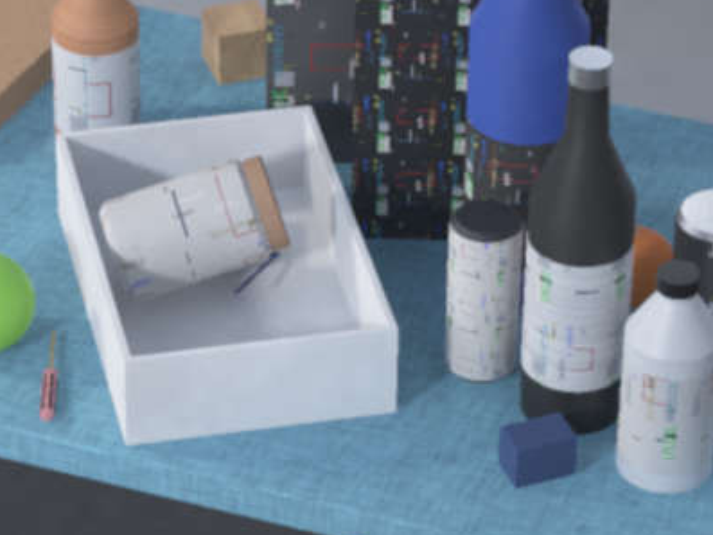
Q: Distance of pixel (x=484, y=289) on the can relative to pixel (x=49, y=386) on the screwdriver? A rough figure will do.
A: I'd say 0.3m.
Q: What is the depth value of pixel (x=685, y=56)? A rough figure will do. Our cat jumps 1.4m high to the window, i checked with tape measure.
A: Depth: 3.5m.
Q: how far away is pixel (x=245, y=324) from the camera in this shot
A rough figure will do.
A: I'd say 3.1m.
